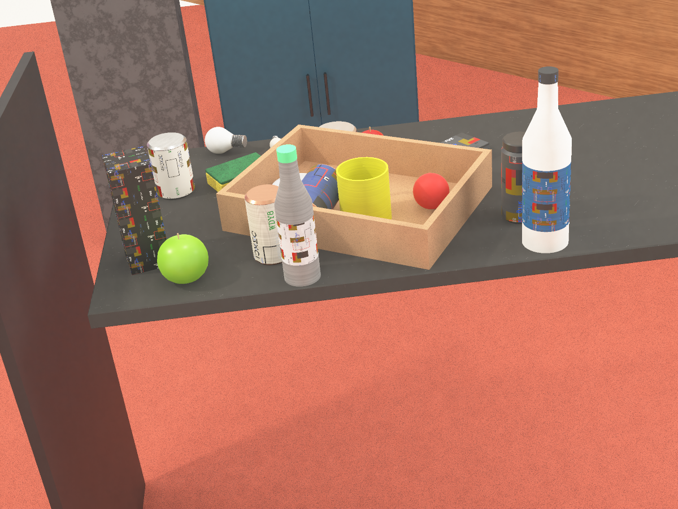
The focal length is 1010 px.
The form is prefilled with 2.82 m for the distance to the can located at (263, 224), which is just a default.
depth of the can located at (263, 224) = 1.65 m
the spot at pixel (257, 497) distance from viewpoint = 2.53 m
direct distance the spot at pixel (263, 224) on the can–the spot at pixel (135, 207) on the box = 0.21 m
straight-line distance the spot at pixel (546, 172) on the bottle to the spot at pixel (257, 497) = 1.32 m
